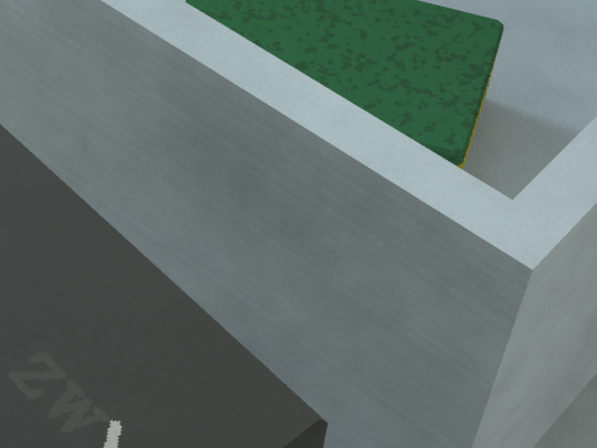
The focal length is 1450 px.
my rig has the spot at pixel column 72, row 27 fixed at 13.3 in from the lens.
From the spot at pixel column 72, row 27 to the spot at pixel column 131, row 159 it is 1.5 in.
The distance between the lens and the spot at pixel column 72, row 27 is 13.3 in.
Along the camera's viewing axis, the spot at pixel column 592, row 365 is 16 in out.
